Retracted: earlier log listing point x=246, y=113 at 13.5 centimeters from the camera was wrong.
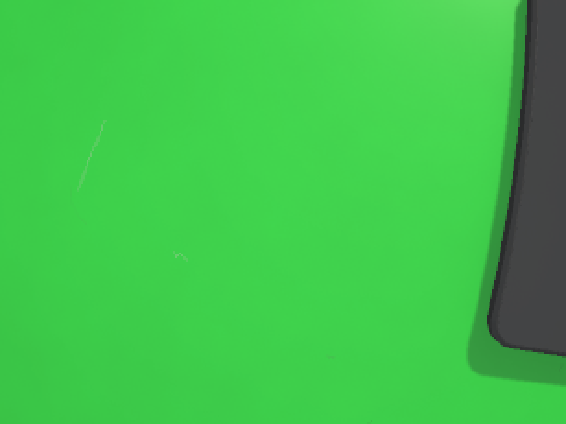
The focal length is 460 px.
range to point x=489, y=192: 14.9 centimeters.
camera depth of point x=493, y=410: 14.8 centimeters.
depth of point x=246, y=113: 15.9 centimeters.
